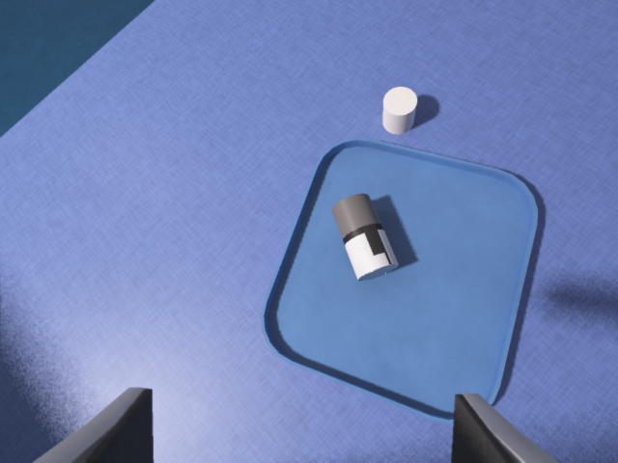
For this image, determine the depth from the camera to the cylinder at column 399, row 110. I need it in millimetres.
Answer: Around 329 millimetres.
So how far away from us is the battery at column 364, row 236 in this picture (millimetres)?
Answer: The depth is 297 millimetres.
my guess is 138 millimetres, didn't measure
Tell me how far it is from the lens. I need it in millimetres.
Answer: It's 297 millimetres away.
